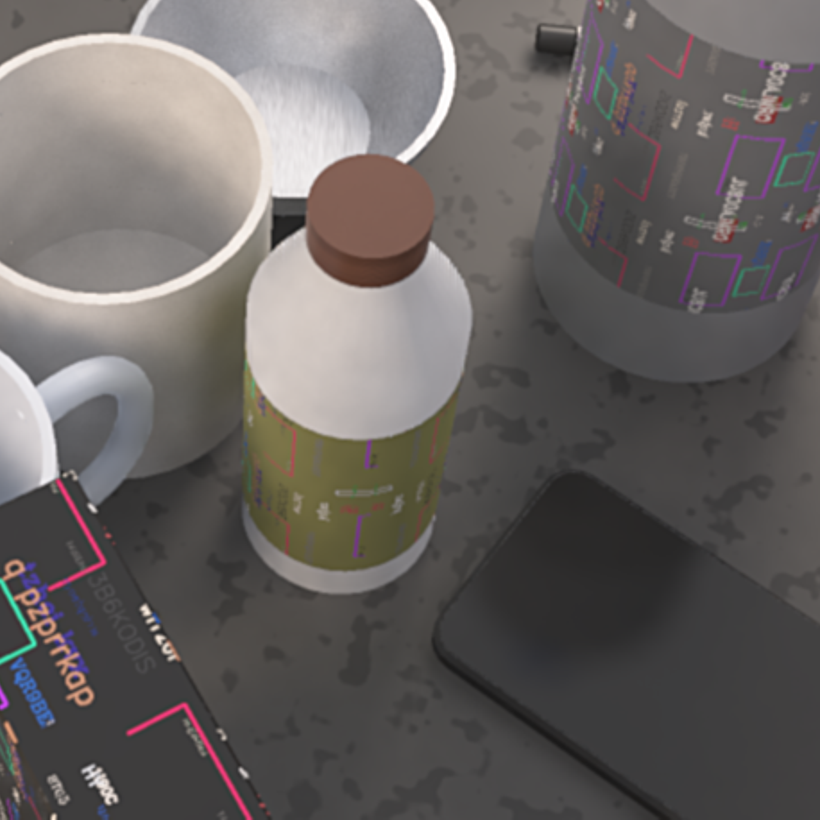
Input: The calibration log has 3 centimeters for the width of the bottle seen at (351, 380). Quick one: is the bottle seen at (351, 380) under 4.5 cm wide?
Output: Yes.
